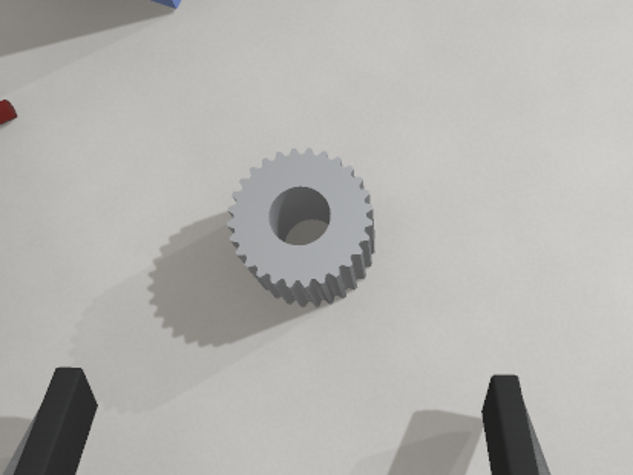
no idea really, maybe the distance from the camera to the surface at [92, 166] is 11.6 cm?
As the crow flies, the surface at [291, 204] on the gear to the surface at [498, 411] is 5.8 cm.
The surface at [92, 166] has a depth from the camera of 16 cm.
